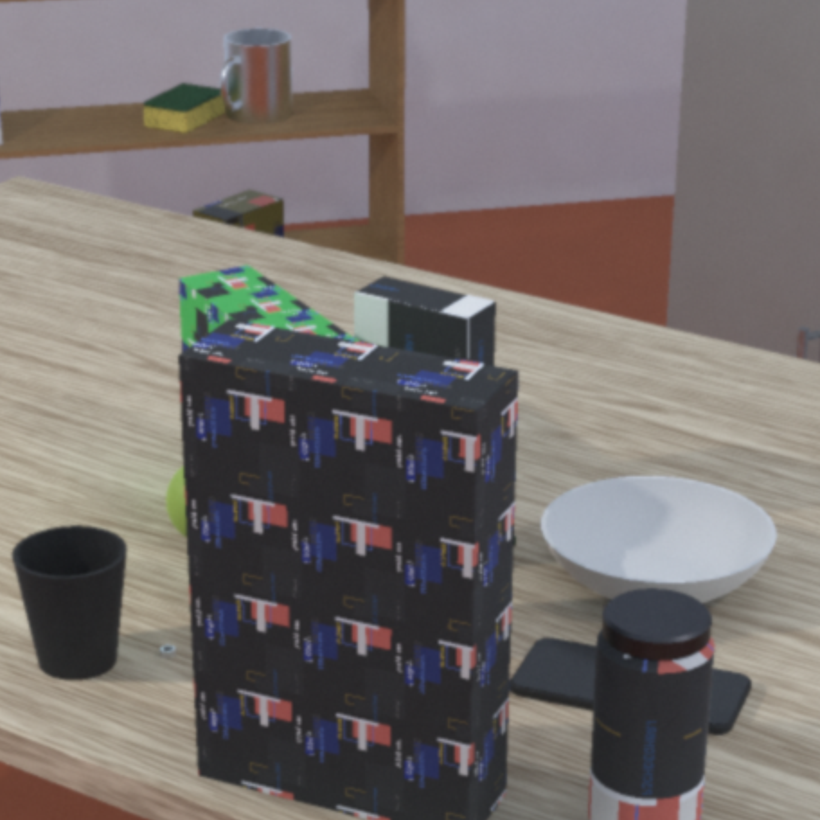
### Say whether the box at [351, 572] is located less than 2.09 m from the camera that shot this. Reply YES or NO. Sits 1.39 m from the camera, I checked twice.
YES.

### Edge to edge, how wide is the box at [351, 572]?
0.2 m

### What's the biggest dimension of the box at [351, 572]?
0.31 m.

